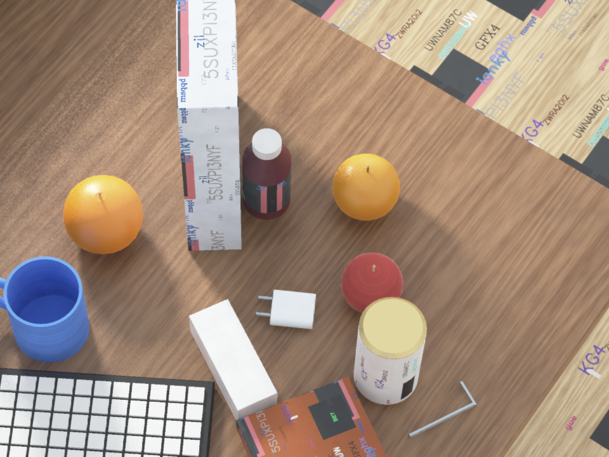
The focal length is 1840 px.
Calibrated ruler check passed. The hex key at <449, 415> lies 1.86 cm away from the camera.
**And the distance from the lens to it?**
That 1.86 cm doesn't fit this picture. I'd estimate 1.86 m.

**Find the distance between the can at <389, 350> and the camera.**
1.77 m

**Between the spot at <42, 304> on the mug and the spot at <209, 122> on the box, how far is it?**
0.32 m

